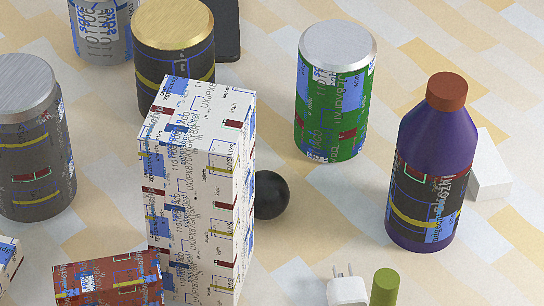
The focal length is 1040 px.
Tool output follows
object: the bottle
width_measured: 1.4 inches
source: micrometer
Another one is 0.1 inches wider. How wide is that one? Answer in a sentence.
That would be 1.5 inches.
